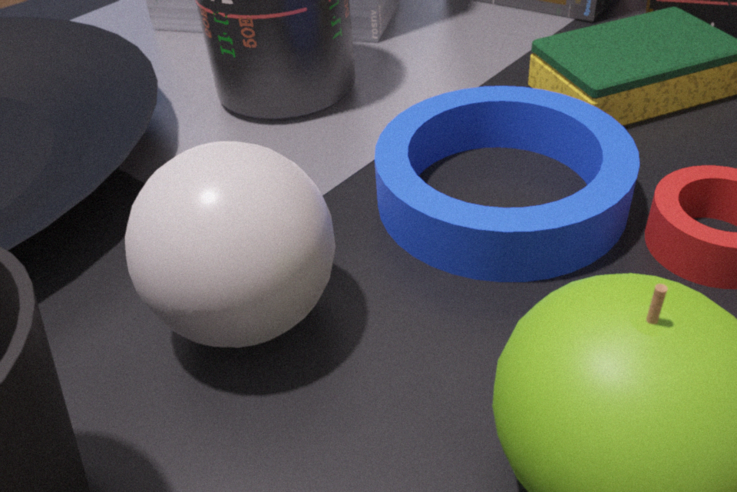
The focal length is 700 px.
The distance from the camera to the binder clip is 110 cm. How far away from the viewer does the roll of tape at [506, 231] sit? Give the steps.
Physical size ~ 9.5 cm
Opposite edges: (376, 184), (634, 184)
Apparent size = 634 - 376 = 258 px
Distance = focal length * physical size / apparent size = 700 * 9.5 / 258 = 25.8 cm
